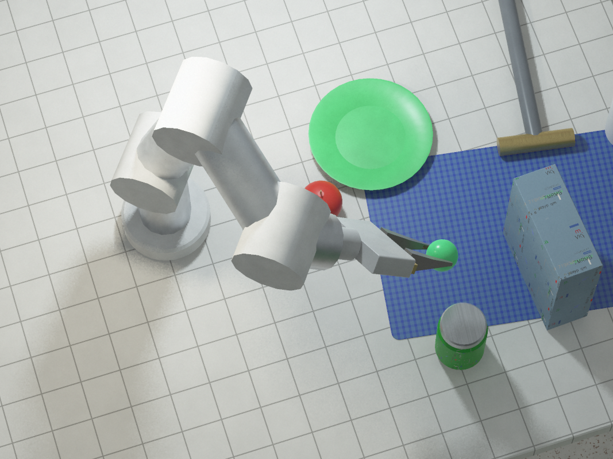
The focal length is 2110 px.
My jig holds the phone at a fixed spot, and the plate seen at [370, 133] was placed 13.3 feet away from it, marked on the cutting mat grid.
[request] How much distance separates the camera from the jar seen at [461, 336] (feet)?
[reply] 12.3
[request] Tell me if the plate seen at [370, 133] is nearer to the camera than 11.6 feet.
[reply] No.
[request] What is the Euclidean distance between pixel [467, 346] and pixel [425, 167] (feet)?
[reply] 1.4
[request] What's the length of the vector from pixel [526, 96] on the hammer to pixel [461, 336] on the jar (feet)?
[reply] 1.8
